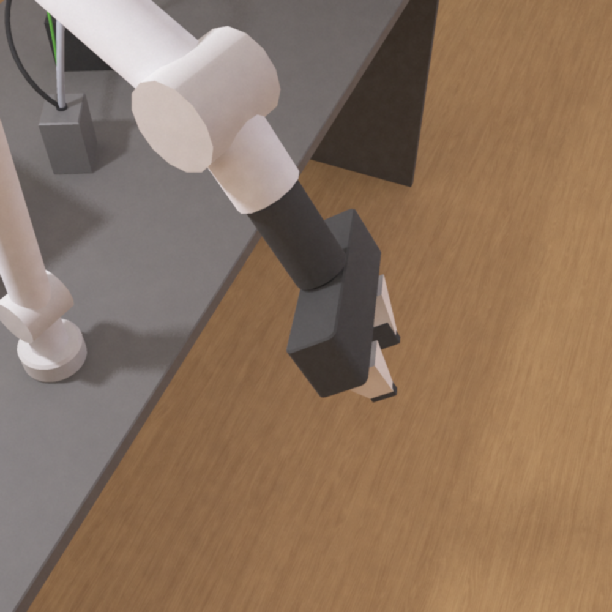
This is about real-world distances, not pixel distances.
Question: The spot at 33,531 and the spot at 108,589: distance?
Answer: Around 74.8 cm, point to point.

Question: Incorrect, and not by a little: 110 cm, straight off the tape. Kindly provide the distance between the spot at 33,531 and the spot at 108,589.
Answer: It comes to 110 cm.

